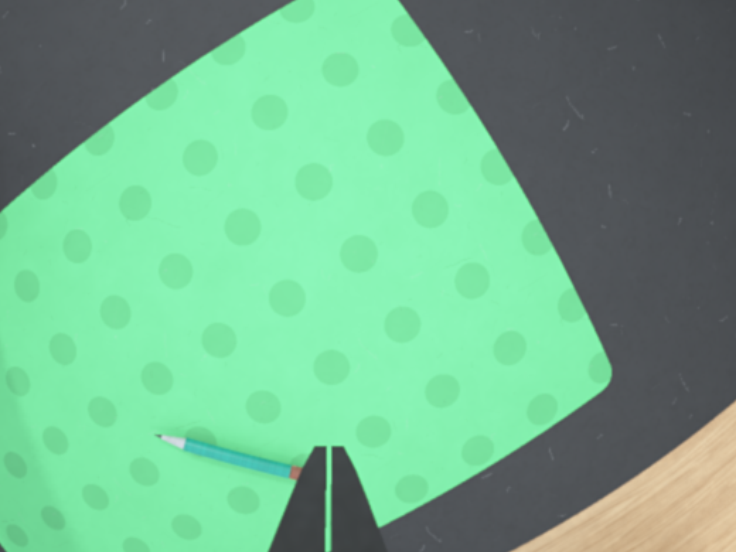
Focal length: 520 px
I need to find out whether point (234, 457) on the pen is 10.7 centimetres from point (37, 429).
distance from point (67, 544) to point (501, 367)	33.8 centimetres
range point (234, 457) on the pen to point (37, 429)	14.6 centimetres
